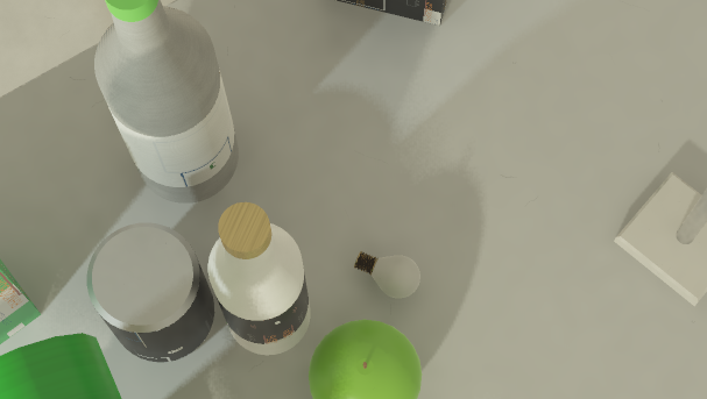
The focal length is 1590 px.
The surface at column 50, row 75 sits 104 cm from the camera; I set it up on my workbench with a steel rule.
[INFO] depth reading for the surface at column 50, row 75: 104 cm
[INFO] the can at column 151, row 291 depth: 90 cm
